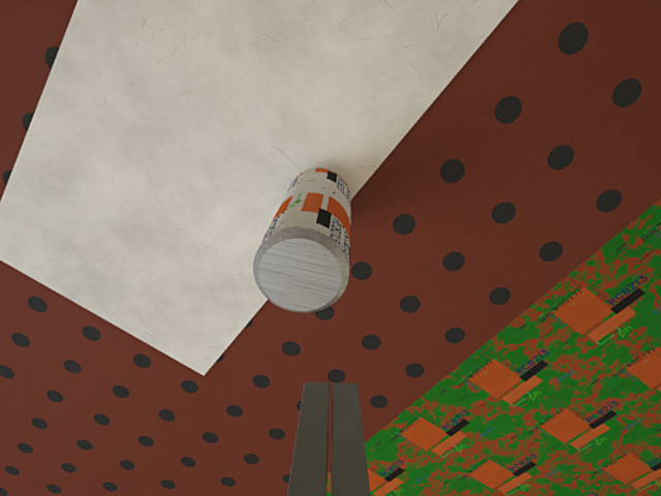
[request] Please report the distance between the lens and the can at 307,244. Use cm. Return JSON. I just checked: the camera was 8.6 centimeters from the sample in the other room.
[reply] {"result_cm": 20.1}
